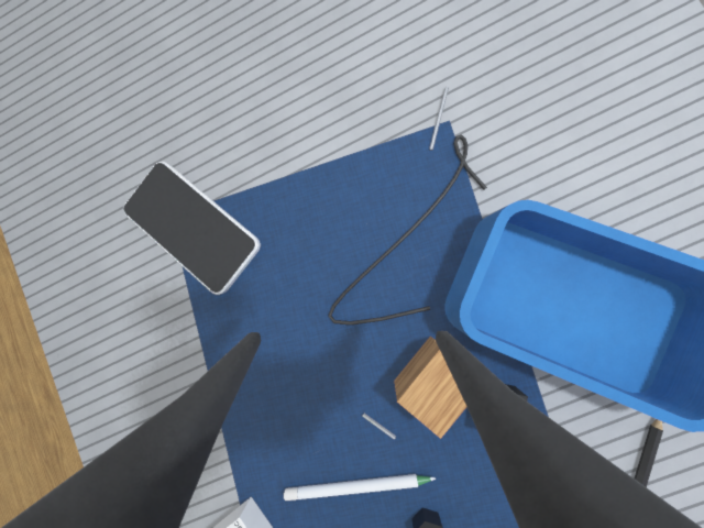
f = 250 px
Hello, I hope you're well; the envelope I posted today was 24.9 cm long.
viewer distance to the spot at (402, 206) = 24.6 cm
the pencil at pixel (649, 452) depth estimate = 21 cm
